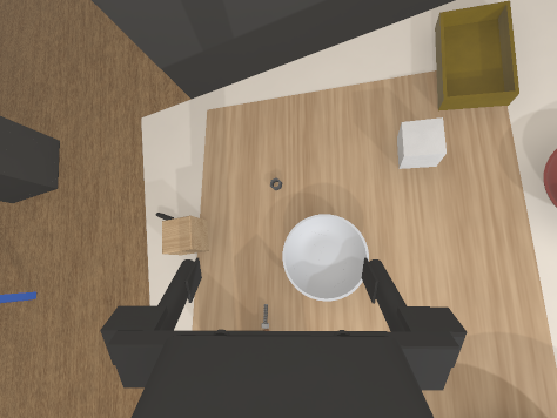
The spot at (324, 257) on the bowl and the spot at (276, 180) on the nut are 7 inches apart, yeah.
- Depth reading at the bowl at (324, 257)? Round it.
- 19 inches
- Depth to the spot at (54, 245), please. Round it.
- 74 inches
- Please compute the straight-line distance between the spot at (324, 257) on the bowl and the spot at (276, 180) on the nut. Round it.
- 7 inches
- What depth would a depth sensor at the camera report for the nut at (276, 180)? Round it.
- 21 inches
